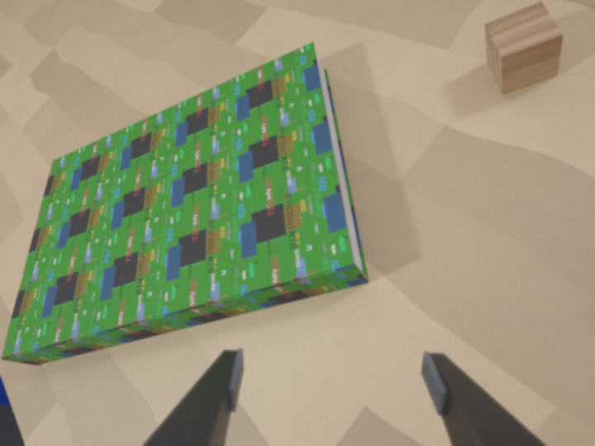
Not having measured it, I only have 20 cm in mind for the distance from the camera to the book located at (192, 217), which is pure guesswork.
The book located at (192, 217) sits 25 cm from the camera.
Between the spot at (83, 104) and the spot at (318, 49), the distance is 27 cm.
